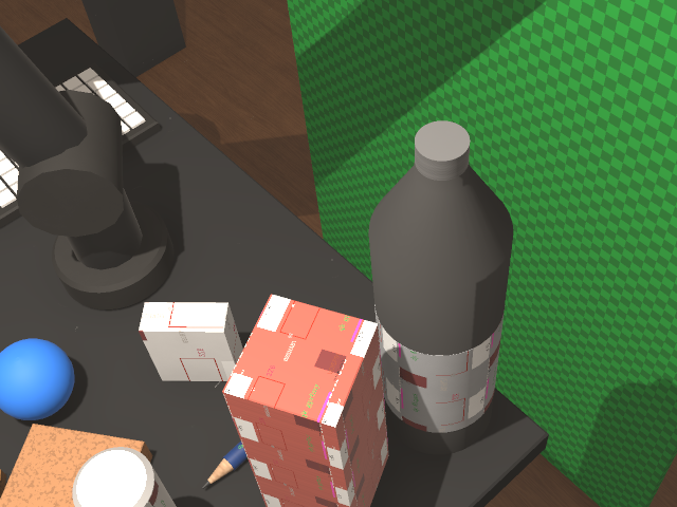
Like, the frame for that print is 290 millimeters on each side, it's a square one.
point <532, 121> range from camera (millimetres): 1051
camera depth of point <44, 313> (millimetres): 830
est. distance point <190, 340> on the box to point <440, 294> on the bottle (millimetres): 258
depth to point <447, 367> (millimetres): 606
